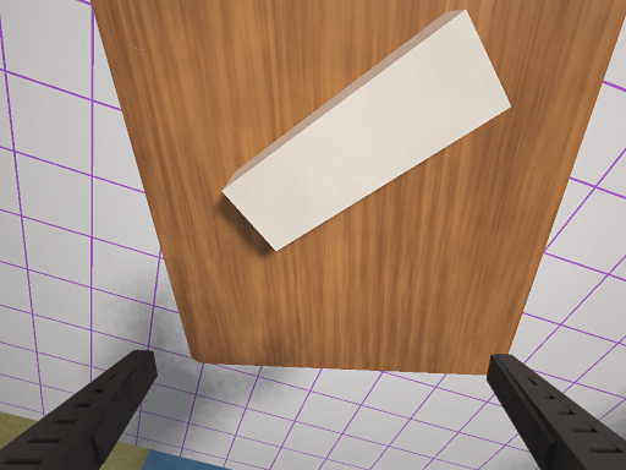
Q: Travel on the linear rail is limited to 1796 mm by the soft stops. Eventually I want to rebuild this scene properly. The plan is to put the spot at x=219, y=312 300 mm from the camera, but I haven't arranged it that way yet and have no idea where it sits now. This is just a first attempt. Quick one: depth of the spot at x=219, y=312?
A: That's 321 mm.
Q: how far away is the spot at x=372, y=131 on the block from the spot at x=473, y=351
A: Around 232 mm.
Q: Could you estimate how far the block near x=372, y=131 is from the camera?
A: It's roughly 196 mm from the lens.
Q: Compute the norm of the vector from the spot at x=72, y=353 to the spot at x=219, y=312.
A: It comes to 174 mm.
